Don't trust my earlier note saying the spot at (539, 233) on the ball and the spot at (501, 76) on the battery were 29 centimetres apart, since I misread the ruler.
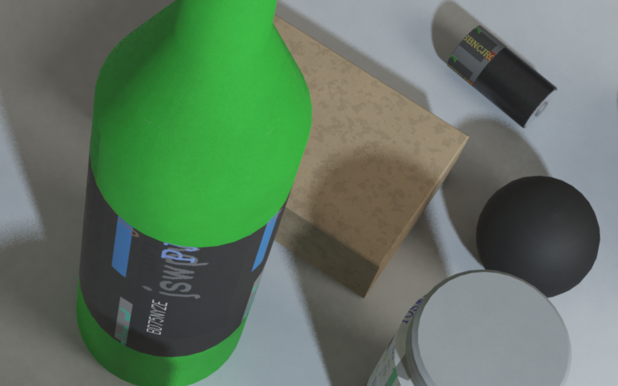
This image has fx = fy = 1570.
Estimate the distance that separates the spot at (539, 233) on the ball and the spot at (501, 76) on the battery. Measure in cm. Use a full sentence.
Measured in 3D, the distance from the spot at (539, 233) on the ball to the spot at (501, 76) on the battery is 10.3 cm.
